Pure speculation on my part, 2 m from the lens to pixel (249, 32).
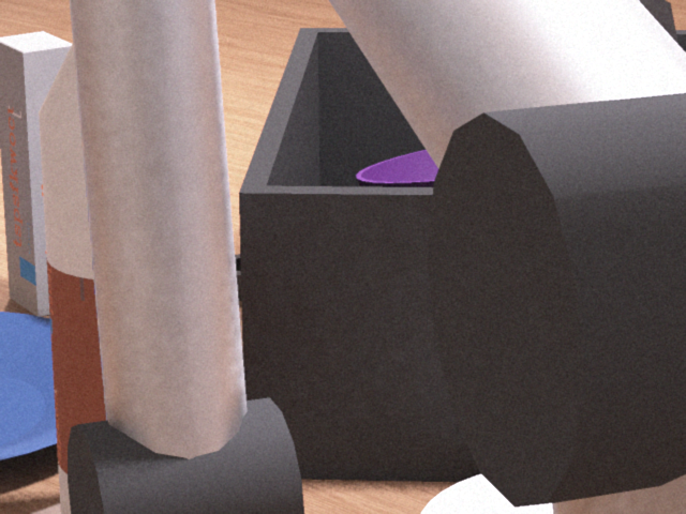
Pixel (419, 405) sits 1.231 m from the camera.
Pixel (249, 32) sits 2.312 m from the camera.
